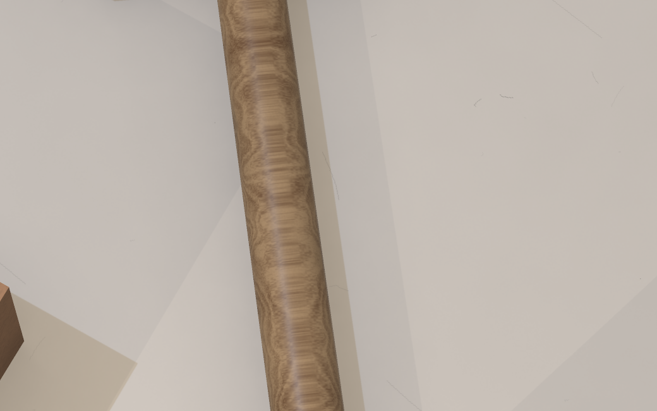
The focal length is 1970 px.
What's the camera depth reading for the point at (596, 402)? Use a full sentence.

The camera sees the point at (596, 402) at a depth of 69.1 cm.

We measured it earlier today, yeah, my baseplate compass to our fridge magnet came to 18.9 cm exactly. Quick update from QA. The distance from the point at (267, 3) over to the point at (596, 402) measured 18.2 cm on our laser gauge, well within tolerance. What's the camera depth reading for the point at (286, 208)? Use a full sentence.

Seen from the camera, the point at (286, 208) lies at a depth of 67.6 cm.

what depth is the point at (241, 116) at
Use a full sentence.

In camera coordinates, the point at (241, 116) has a depth of 69 cm.

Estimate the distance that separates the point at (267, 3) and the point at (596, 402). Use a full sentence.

The 3D distance between the point at (267, 3) and the point at (596, 402) comes to 18.2 cm.

